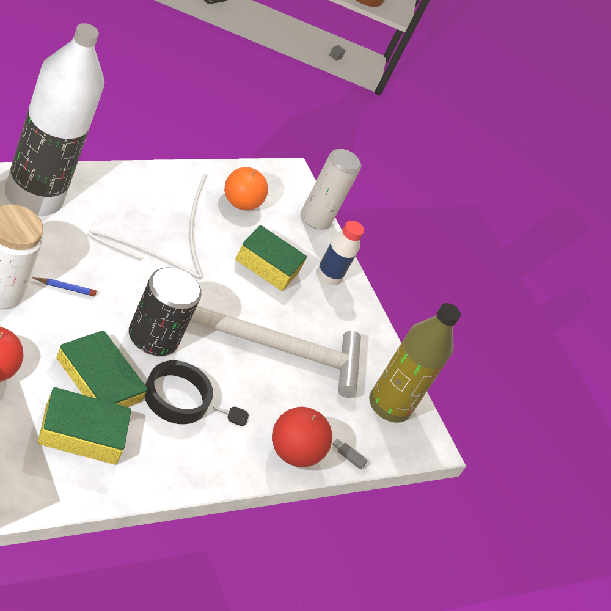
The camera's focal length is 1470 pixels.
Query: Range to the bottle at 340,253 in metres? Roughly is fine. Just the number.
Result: 2.2
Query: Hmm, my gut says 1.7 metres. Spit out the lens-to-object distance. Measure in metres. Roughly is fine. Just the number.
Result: 2.2
